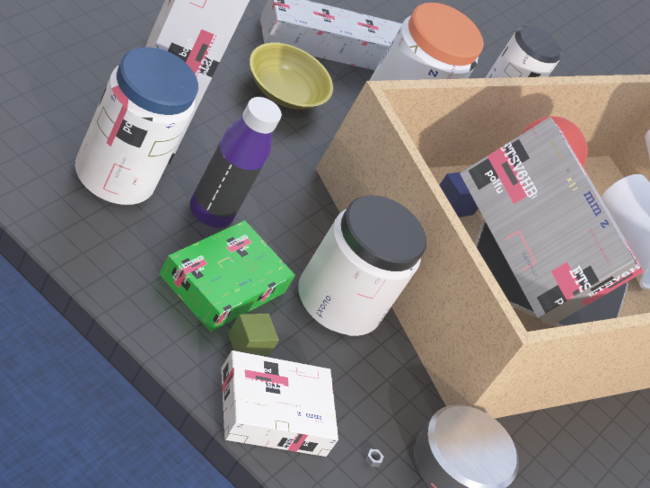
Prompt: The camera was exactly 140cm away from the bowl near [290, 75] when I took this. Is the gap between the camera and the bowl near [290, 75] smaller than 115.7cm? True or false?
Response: False.

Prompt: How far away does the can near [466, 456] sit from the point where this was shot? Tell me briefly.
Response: The depth is 113.5cm.

